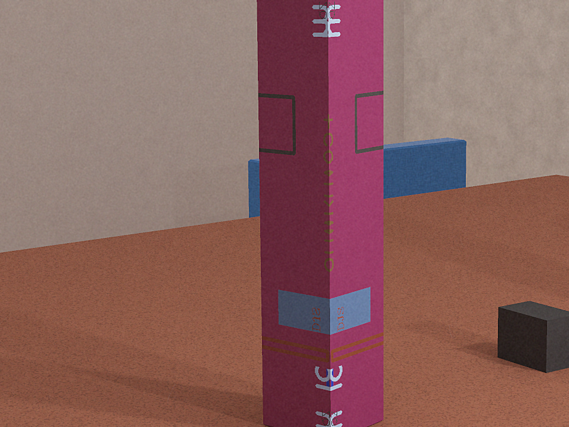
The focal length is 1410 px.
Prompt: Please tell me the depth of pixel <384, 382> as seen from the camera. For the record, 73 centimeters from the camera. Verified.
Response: 73 centimeters

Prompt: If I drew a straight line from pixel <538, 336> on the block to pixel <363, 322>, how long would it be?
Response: 14 centimeters

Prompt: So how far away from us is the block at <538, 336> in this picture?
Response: 75 centimeters

